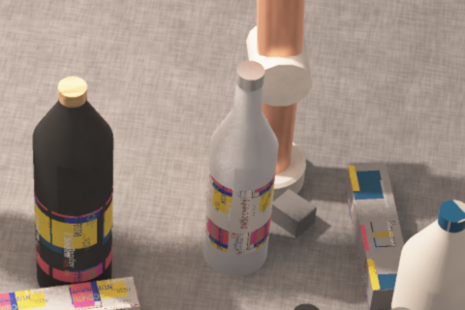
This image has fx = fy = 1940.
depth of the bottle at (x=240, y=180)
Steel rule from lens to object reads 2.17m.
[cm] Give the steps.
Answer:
Distance from the camera = 217.0 cm (given)
No estimate is needed, so the answer is 217.0 cm.
